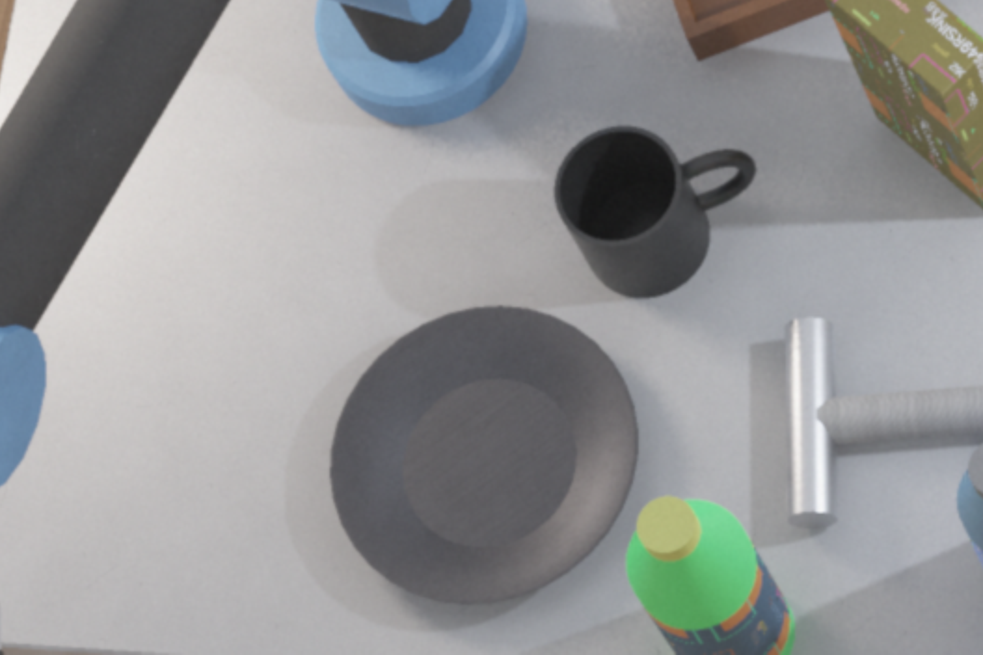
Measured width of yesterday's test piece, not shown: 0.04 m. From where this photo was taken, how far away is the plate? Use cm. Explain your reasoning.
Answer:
Physical size ≈ 17.0 cm
Edges: (371, 567), (595, 343)
Size in pixels = √((595 − 371)² + (567 − 343)²) = 317 px
Focal length ≈ 5420 px
Depth = focal length × physical size ÷ size in pixels = 5420 × 17.0 ÷ 317 = 290.7 cm
